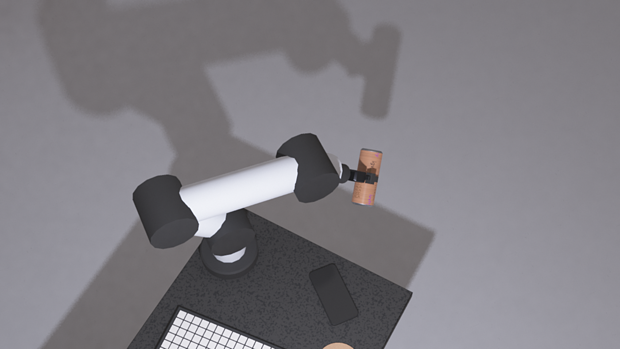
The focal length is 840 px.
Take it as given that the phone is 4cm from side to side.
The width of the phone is 4cm.
